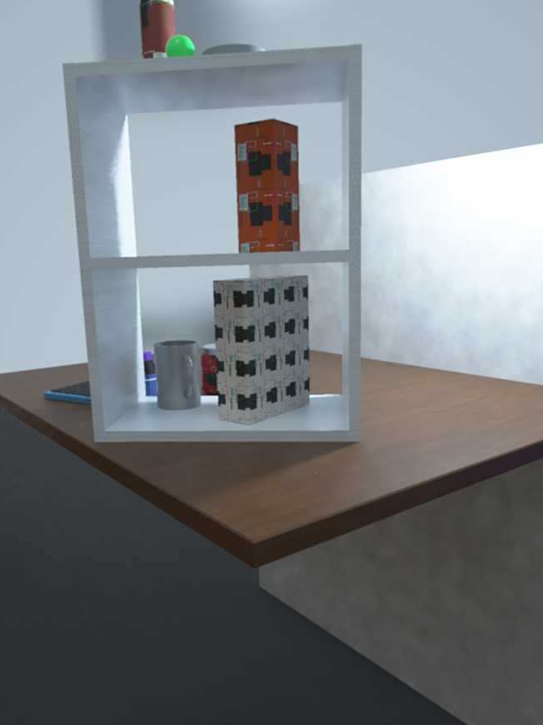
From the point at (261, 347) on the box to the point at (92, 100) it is 43.7 centimetres.
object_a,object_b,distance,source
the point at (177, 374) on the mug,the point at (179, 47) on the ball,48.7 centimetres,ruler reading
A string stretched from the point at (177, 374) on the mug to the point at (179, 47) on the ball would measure 48.7 centimetres.
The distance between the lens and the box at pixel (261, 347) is 97.6 centimetres.
